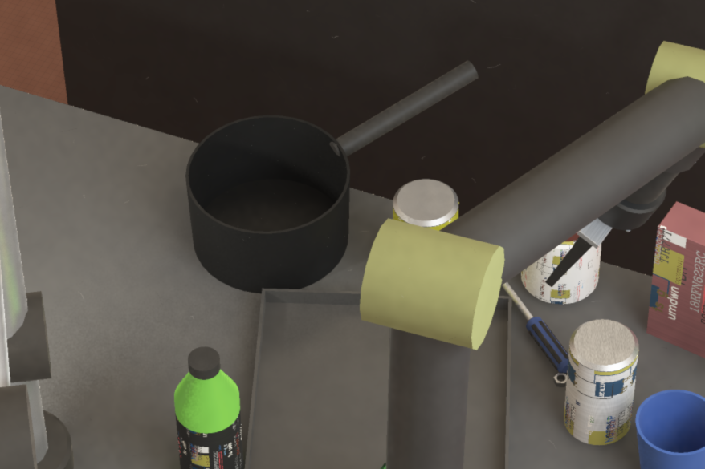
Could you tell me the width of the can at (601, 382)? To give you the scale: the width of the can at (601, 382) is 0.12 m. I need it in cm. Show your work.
Real span = 12.0 cm (as stated)
No estimate is needed, so the answer is 12.0 cm.
